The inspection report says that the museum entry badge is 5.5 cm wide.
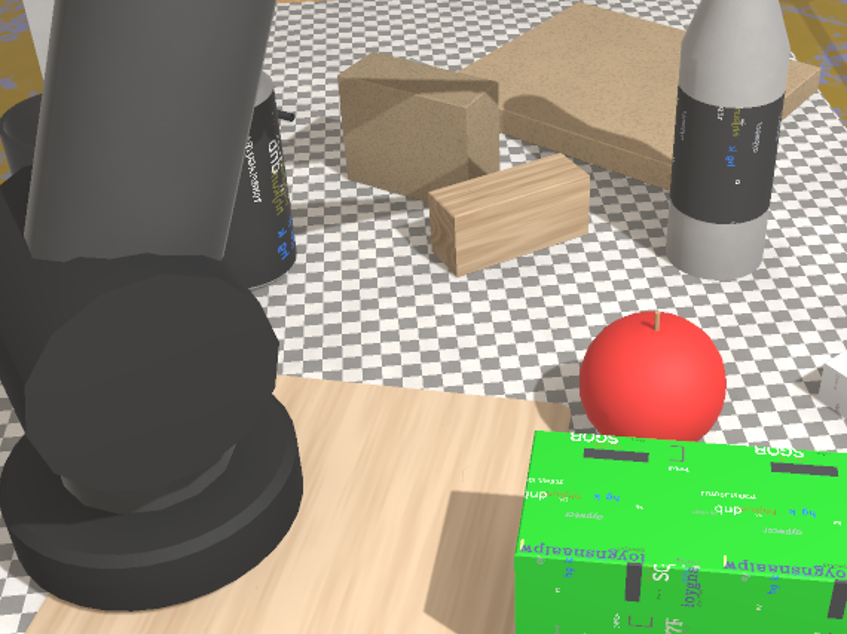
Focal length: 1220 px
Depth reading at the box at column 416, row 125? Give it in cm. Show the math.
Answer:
Physical size ≈ 10.5 cm
Edges: (342, 113), (498, 150)
Size in the image = √((498 - 342)² + (150 - 113)²) = 160 px
Depth = focal length · physical size / size in the image = 1220 · 10.5 / 160 = 80.1 cm
